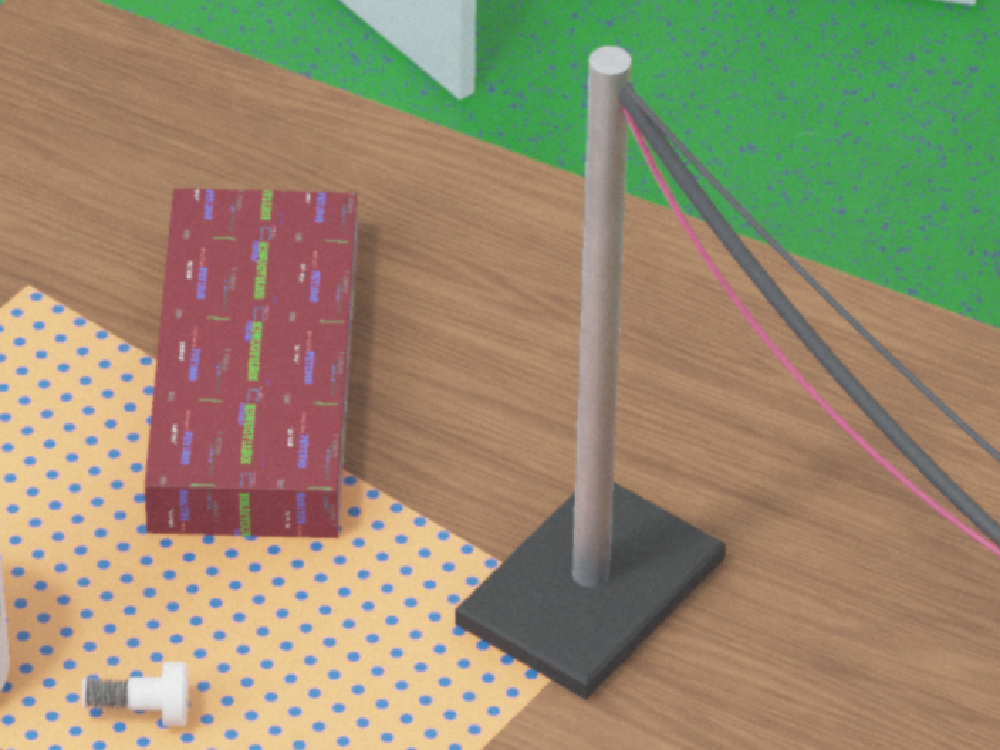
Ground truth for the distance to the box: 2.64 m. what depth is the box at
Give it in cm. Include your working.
Distance ≈ 264.0 cm (given)
So the depth is 264.0 cm.
